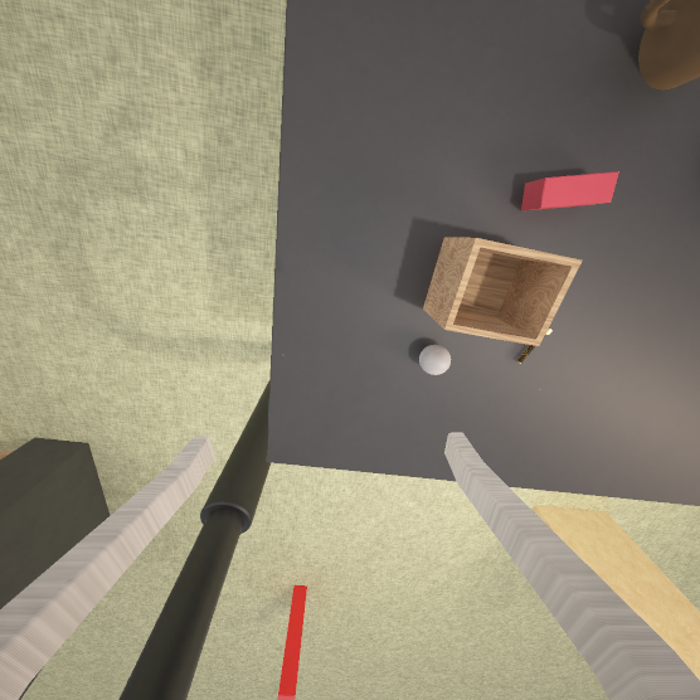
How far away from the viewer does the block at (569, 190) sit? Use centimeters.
about 26.5 centimeters
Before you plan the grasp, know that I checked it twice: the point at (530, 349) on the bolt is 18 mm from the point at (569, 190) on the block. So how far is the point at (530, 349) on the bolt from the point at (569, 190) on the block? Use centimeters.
It looks closer to 18.5 centimeters, so I'd double-check that 18 mm.
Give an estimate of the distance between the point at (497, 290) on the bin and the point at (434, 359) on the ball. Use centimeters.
about 11.7 centimeters
